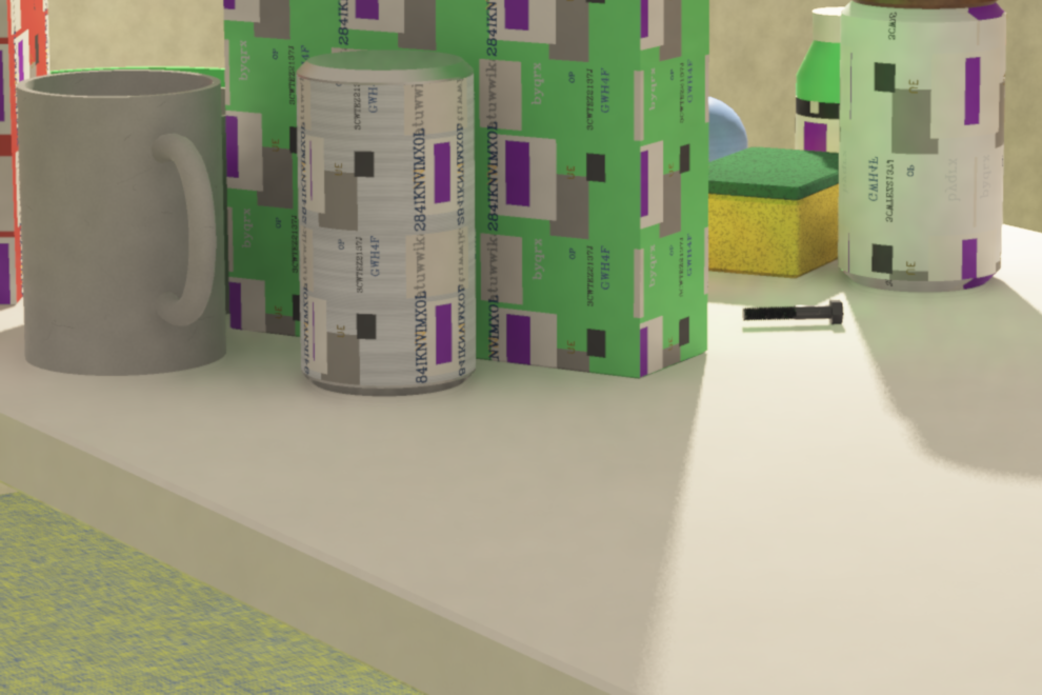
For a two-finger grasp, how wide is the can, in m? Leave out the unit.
0.06

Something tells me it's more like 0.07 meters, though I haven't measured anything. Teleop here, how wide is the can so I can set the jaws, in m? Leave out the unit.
0.06

